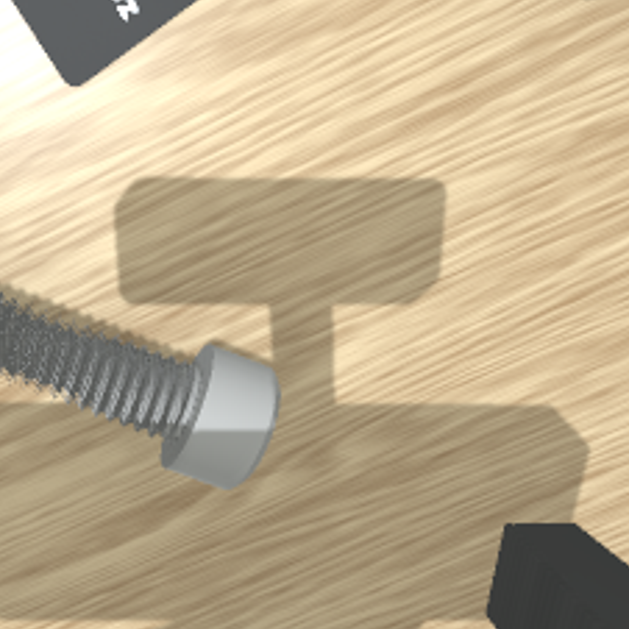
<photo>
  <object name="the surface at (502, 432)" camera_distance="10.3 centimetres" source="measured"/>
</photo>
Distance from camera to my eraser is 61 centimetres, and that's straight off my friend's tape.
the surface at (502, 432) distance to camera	10.3 centimetres
